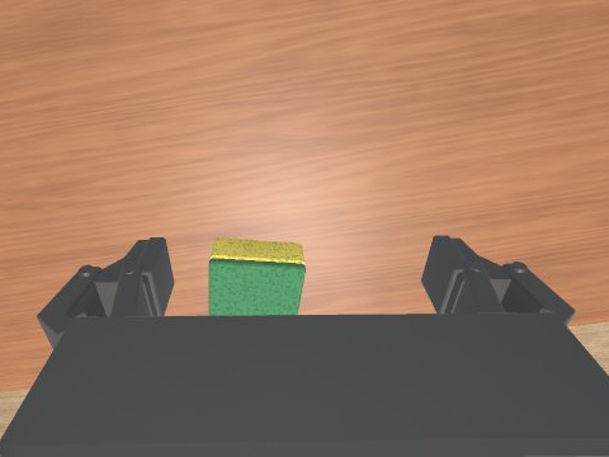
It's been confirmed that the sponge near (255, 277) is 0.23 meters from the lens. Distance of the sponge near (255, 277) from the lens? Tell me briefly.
0.23 meters, going by the figure you gave.

